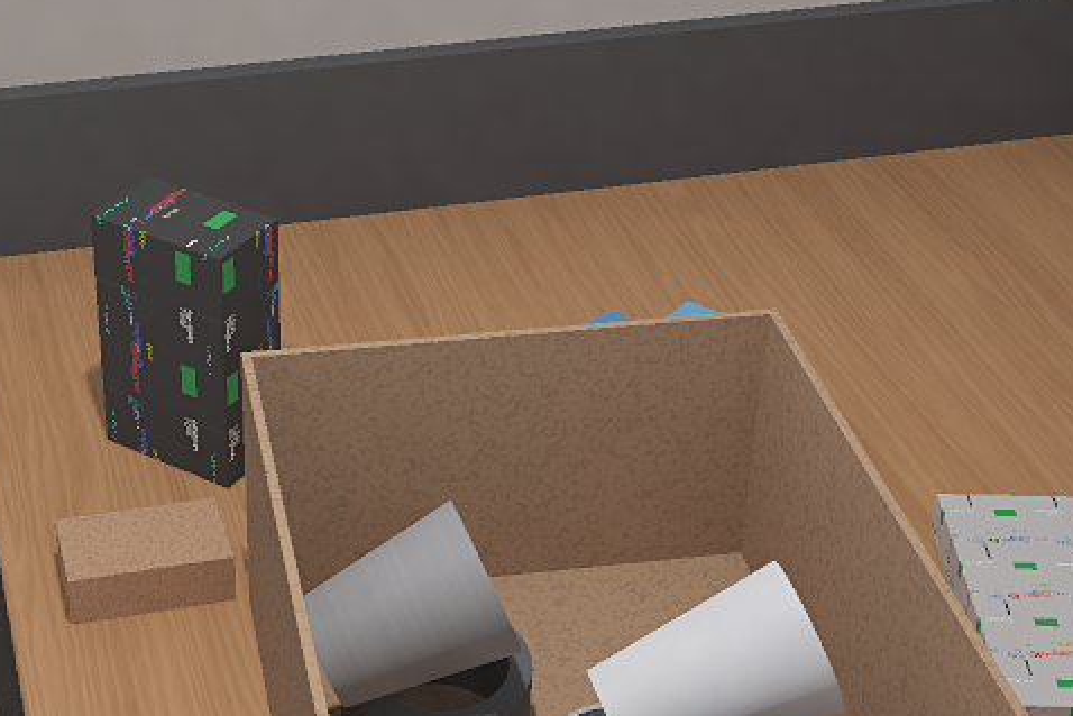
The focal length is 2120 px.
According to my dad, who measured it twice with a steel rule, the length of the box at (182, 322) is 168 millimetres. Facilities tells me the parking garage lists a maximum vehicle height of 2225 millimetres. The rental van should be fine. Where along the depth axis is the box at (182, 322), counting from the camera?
The scene depth at the box at (182, 322) is 1204 millimetres.
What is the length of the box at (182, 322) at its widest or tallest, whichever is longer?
The span of the box at (182, 322) along its longest direction is 168 millimetres.
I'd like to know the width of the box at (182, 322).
The true width of the box at (182, 322) is 106 millimetres.
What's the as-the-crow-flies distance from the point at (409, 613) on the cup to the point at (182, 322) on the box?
From the point at (409, 613) on the cup to the point at (182, 322) on the box it is 292 millimetres.
